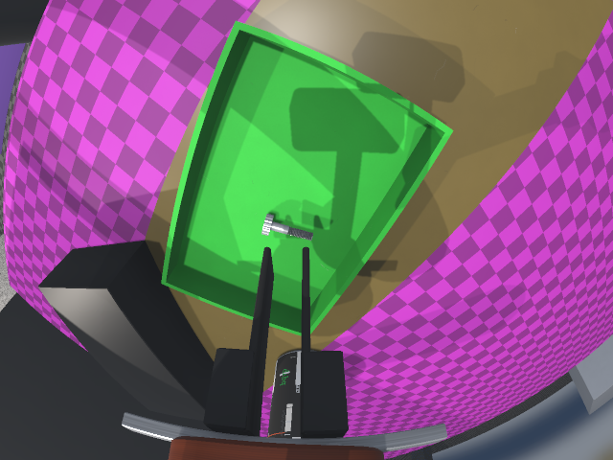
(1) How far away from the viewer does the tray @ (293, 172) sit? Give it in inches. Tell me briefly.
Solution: It's about 6.9 inches away.
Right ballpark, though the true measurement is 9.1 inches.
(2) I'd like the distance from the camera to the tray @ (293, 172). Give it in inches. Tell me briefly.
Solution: Depth: 9.1 inches.
